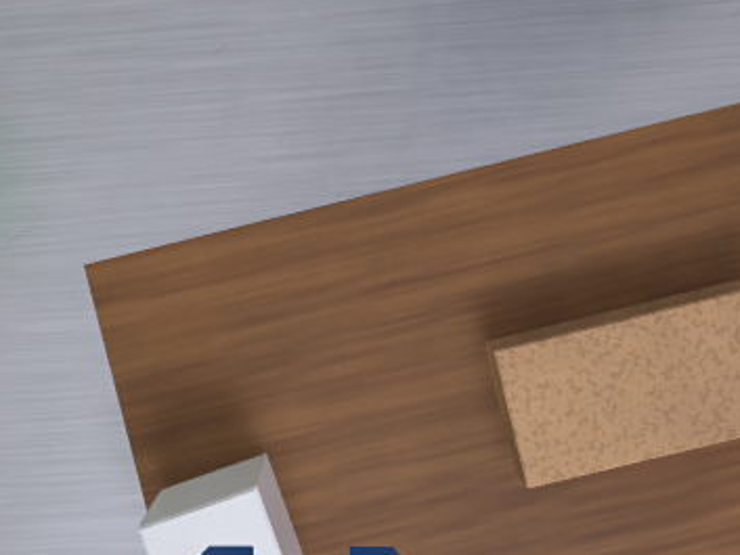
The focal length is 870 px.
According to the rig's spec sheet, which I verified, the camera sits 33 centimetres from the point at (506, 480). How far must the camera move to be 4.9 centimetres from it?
28.1 centimetres
